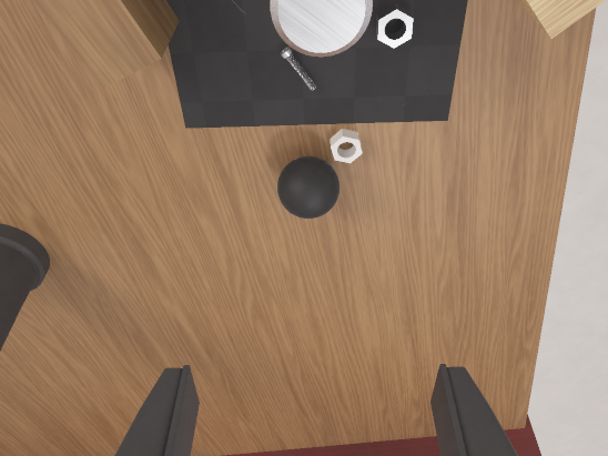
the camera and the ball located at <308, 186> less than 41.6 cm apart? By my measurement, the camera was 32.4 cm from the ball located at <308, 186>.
yes
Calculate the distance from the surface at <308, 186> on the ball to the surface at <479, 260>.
17.3 cm
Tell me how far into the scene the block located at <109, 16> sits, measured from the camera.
24.2 cm
